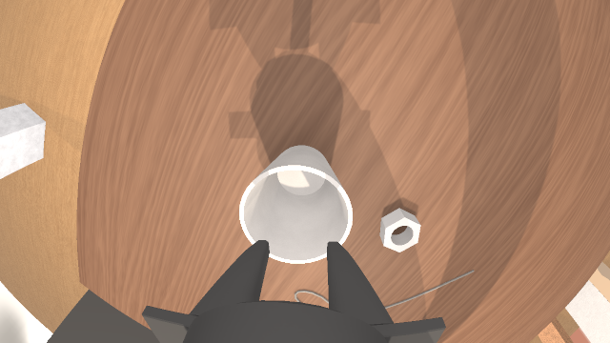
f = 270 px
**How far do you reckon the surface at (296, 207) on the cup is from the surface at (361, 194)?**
6.9 cm

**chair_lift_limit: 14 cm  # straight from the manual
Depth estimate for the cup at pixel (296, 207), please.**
24.5 cm

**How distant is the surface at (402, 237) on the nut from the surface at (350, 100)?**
15.7 cm

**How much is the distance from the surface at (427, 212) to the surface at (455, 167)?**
5.9 cm

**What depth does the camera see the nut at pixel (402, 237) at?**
27.2 cm

